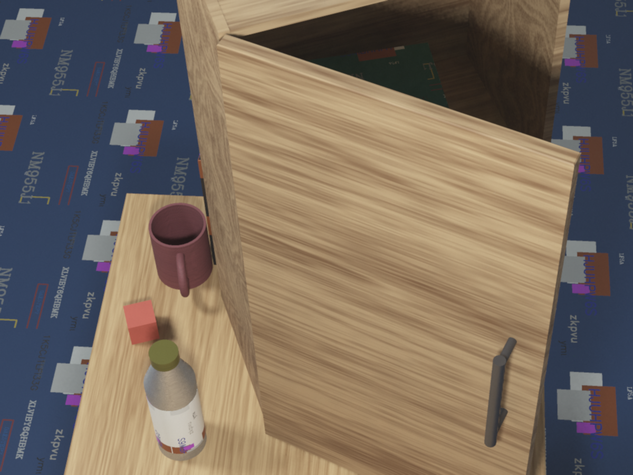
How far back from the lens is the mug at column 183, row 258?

approximately 1613mm

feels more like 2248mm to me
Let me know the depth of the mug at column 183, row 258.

approximately 1613mm

